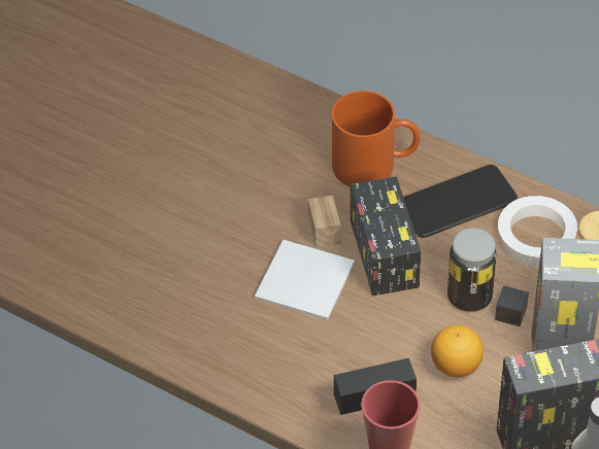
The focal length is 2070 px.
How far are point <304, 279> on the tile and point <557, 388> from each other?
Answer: 0.45 metres
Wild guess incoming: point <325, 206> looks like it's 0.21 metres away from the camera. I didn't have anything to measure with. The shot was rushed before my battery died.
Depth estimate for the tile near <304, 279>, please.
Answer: 2.82 metres
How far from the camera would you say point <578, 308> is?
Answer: 2.61 metres
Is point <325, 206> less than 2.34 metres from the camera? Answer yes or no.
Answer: no
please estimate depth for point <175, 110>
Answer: 3.03 metres
